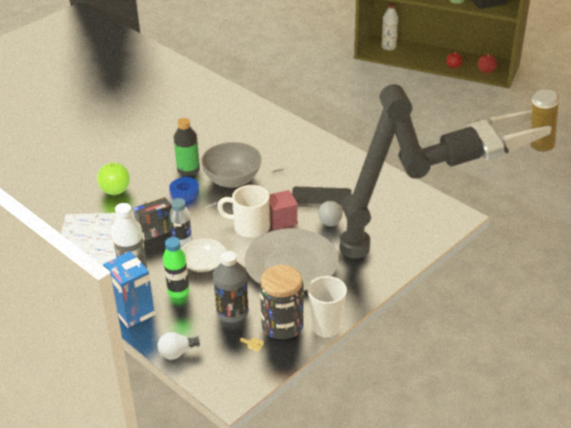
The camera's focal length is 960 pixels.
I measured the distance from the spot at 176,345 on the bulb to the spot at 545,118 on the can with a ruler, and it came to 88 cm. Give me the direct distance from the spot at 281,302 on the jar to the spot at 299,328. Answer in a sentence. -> Going straight from the spot at 281,302 on the jar to the spot at 299,328 covers 10 cm.
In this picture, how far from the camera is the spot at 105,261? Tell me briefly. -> The spot at 105,261 is at a depth of 210 cm.
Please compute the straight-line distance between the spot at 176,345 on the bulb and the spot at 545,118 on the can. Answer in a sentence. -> A straight line from the spot at 176,345 on the bulb to the spot at 545,118 on the can would be 88 cm long.
